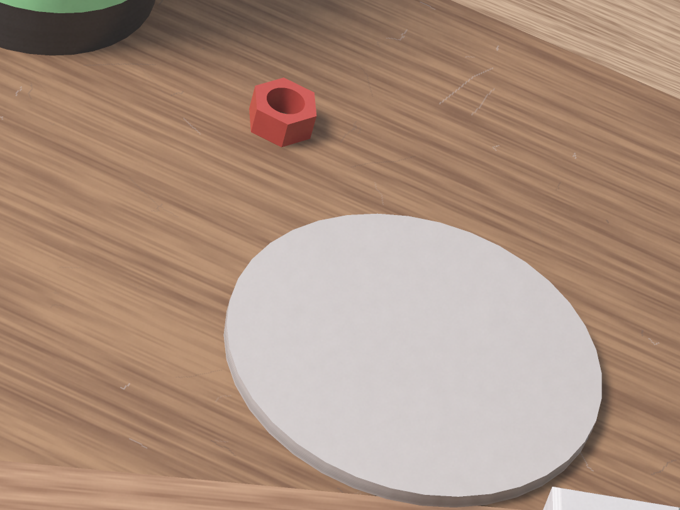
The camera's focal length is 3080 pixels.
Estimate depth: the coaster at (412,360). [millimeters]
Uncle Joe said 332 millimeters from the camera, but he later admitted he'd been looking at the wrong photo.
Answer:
~760 millimeters
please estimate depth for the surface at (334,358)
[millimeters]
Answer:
~755 millimeters
